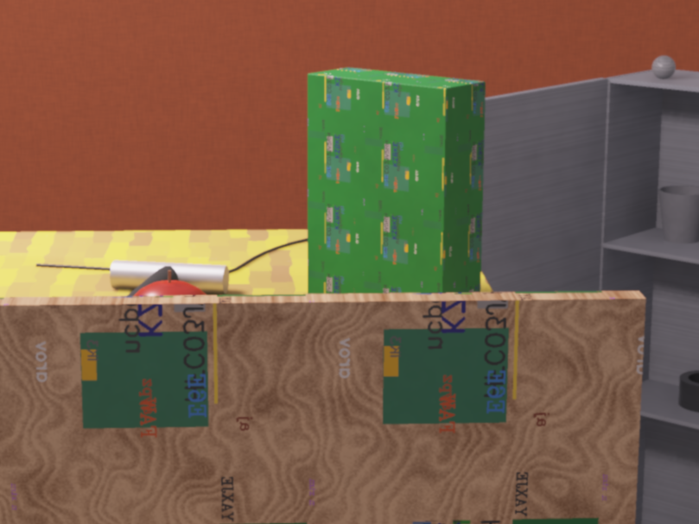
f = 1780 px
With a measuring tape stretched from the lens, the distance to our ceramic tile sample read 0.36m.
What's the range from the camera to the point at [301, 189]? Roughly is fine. about 4.5m
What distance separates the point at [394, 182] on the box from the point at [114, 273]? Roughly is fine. about 0.3m
